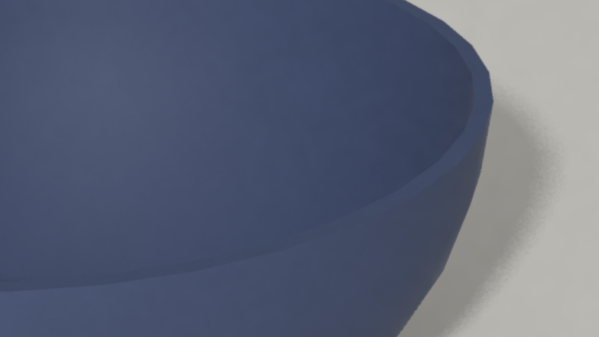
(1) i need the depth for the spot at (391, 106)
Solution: about 388 mm
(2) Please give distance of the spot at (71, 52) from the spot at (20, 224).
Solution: about 36 mm
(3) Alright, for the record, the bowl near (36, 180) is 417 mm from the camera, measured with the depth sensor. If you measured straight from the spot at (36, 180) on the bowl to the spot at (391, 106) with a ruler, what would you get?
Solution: about 77 mm
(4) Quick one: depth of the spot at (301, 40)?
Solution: about 406 mm
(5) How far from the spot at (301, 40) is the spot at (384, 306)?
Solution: about 100 mm
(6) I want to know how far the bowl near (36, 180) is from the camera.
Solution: 417 mm
